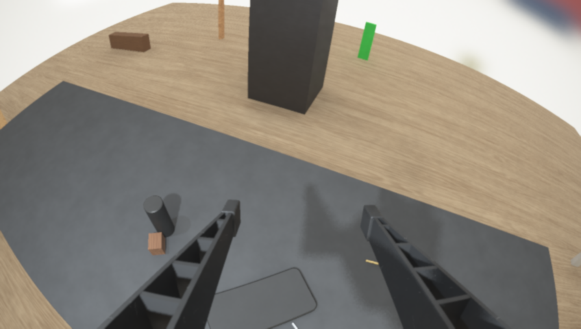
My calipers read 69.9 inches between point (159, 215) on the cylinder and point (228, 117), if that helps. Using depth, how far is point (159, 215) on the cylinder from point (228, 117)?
69.9 inches

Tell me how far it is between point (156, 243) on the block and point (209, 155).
11.1 inches

